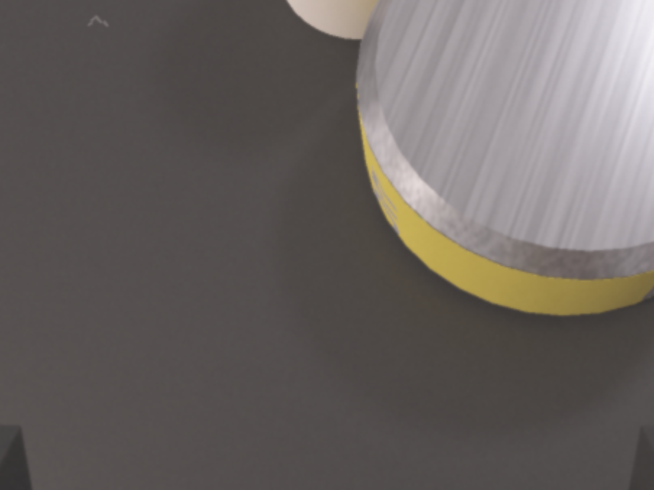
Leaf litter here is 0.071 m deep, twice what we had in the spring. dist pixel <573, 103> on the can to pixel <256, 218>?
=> 0.076 m.
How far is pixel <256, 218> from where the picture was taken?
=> 0.194 m.
